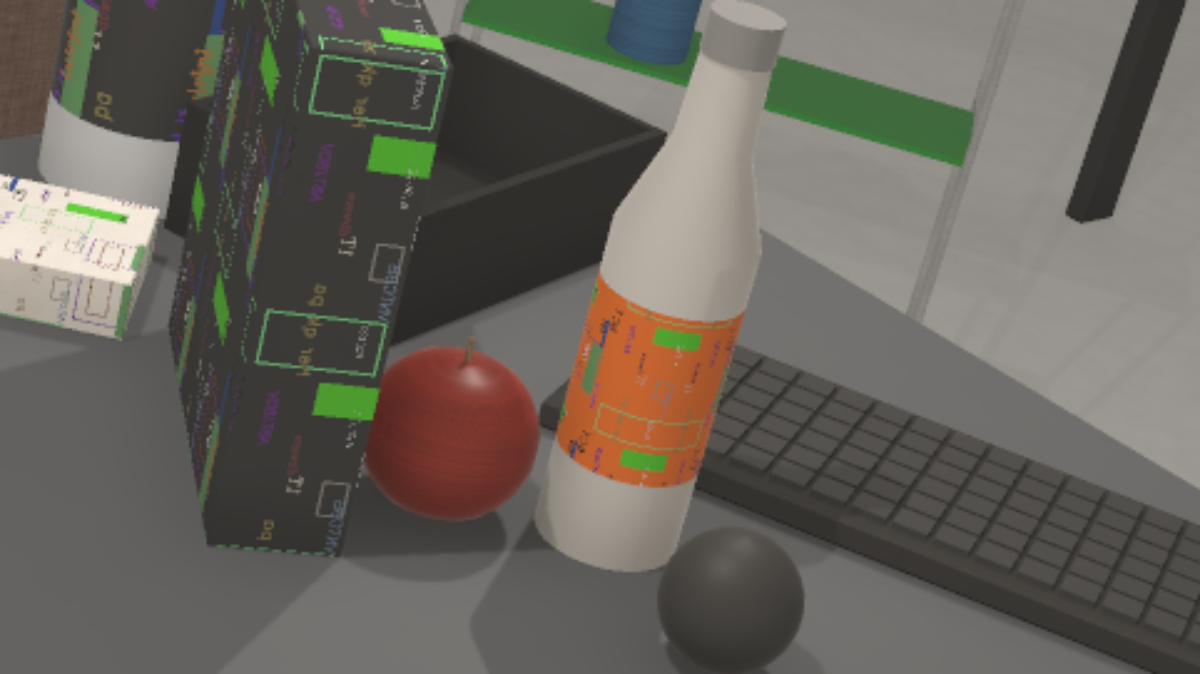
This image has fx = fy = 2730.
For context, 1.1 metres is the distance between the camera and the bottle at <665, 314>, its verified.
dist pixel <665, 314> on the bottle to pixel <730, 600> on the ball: 0.121 metres
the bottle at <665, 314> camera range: 1.1 metres
